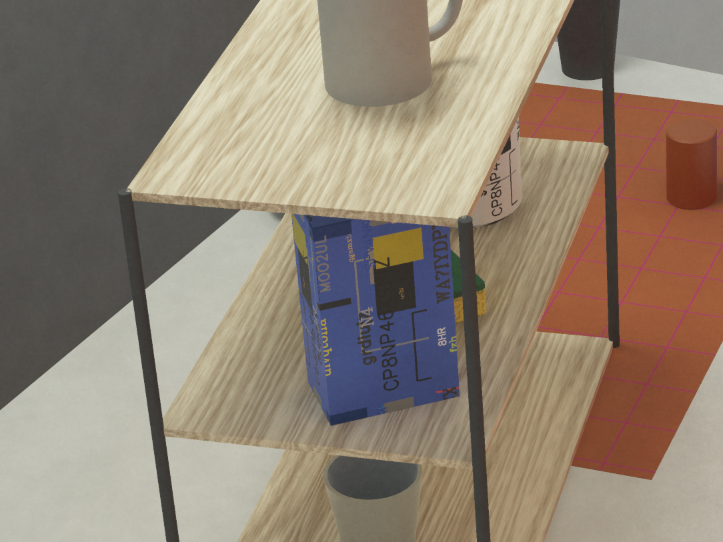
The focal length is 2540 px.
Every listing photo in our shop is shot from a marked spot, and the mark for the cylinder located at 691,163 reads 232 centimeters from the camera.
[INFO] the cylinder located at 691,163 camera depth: 232 centimeters
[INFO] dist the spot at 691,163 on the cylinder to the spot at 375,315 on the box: 69 centimeters
